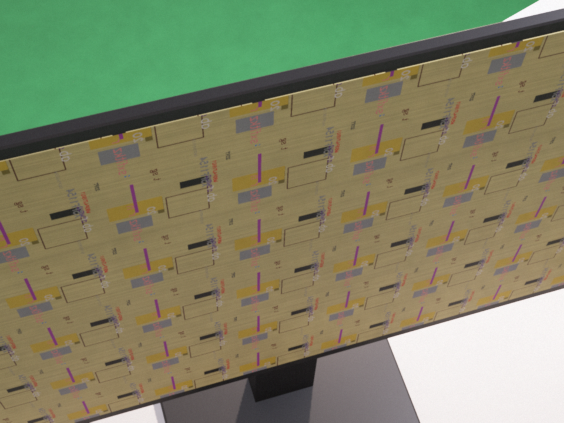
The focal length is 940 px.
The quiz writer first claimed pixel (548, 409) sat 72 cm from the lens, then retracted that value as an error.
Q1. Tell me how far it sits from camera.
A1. Roughly 86.4 cm.

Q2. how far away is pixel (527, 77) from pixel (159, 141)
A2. Around 20.2 cm.

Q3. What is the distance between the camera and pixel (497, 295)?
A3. It's roughly 77.6 cm from the lens.

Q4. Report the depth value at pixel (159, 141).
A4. About 45.3 cm from the camera.

